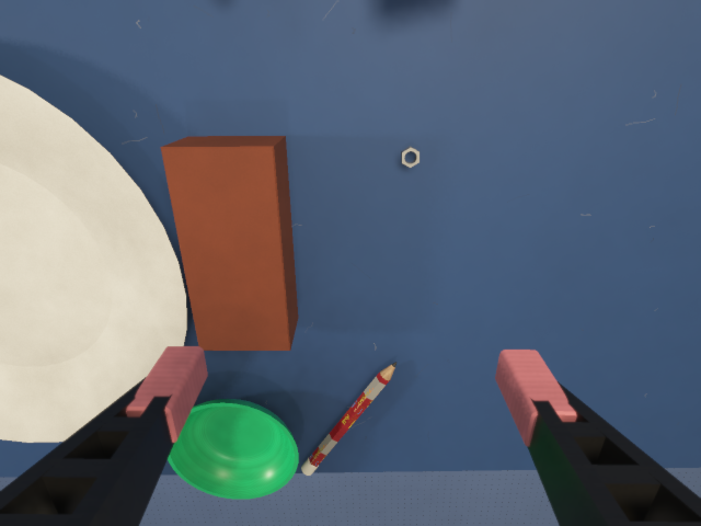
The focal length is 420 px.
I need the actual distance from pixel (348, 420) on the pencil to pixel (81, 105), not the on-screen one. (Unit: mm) 258
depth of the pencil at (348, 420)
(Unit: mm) 303
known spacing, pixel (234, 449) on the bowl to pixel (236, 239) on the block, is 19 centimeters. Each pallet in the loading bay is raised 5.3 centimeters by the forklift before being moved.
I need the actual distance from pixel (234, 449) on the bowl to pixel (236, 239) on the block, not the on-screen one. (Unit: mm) 190
